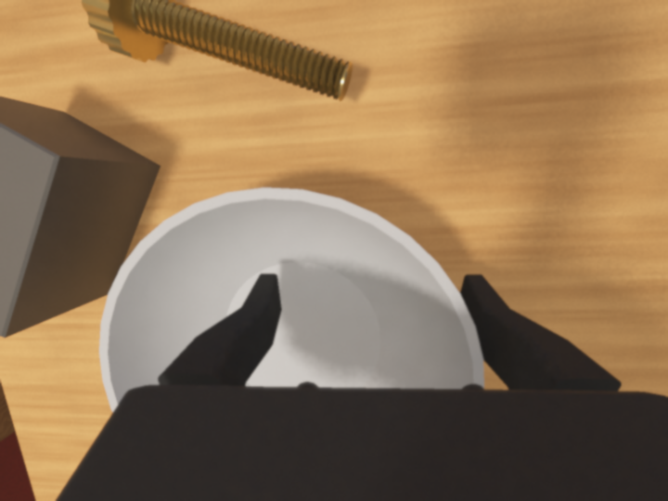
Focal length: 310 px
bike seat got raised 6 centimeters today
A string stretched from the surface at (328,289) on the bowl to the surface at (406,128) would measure 7 centimeters.
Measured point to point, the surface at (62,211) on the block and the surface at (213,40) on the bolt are 7 centimeters apart.
